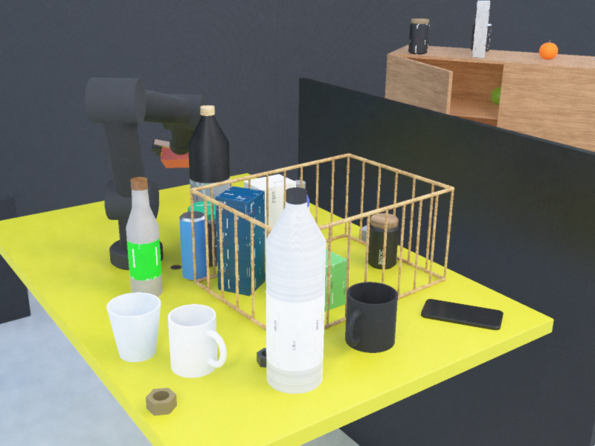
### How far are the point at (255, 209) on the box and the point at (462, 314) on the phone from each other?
429 mm

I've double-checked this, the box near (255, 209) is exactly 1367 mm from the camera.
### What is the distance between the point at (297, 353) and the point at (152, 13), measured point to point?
2639 mm

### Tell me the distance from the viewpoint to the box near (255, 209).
1367 mm

